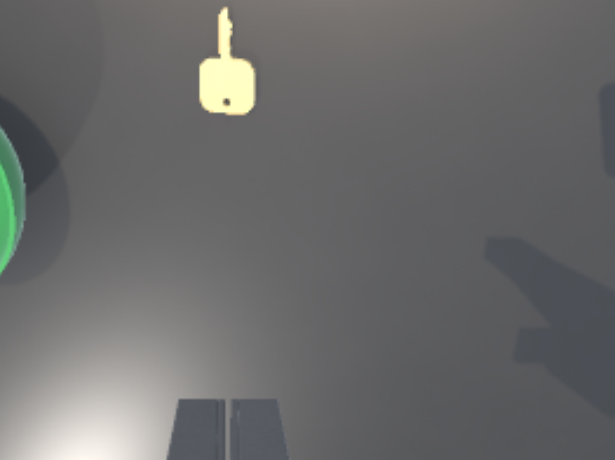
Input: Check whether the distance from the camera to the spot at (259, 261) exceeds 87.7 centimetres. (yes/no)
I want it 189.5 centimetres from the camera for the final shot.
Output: No
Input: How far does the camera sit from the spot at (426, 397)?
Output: ~42.5 centimetres
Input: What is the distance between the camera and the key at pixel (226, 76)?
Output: ~36.7 centimetres
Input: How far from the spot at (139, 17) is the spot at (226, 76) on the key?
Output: ~5.3 centimetres
